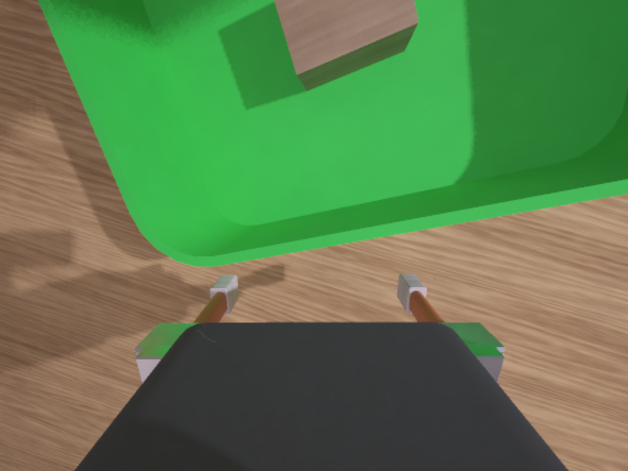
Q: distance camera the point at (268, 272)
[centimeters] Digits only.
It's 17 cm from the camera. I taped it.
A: 17
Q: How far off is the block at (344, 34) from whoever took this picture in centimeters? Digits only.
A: 10
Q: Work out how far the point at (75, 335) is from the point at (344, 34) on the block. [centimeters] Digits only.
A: 30
